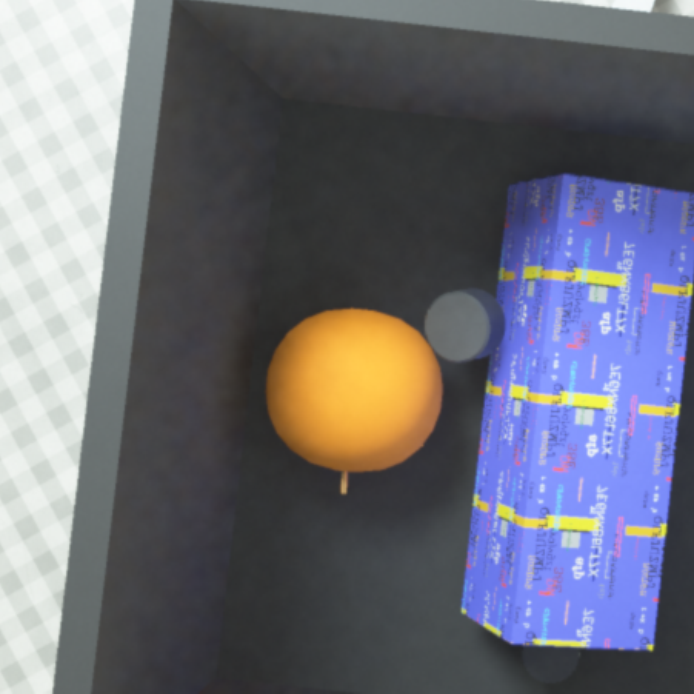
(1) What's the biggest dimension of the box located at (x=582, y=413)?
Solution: Approx. 0.196 meters.
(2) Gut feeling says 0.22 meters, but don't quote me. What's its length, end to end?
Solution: Approx. 0.196 meters.
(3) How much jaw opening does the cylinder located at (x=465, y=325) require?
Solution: Approx. 0.035 meters.
